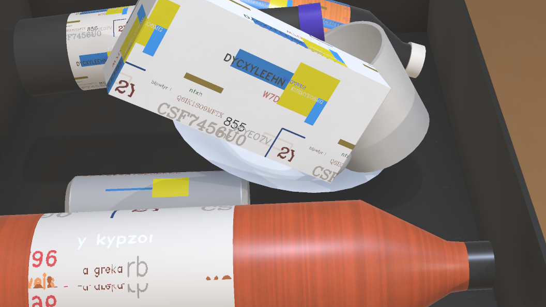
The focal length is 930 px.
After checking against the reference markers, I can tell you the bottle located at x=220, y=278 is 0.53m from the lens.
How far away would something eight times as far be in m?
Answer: 4.24m
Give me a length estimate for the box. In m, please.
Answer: about 0.174m
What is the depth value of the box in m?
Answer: about 0.595m
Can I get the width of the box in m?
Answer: about 0.087m
